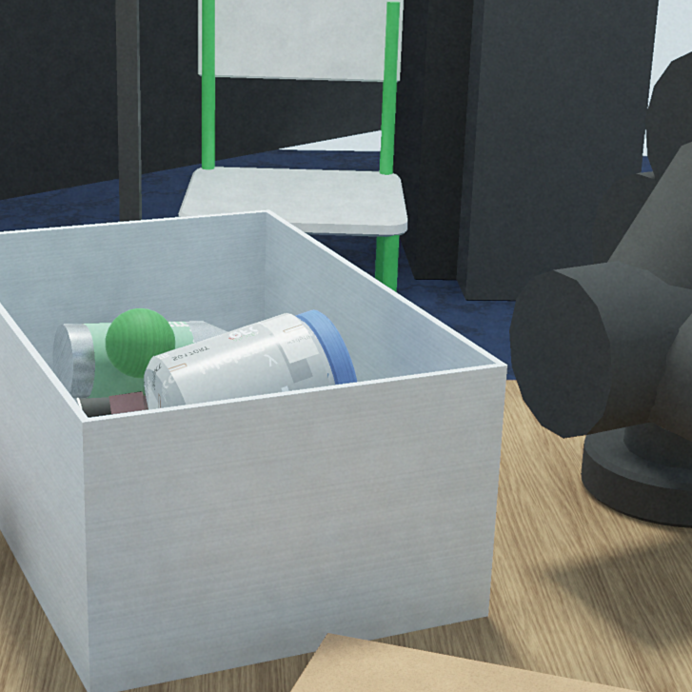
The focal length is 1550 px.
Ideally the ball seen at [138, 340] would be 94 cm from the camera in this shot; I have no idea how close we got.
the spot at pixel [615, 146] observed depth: 388.3 cm.
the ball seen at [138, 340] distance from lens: 99.7 cm.
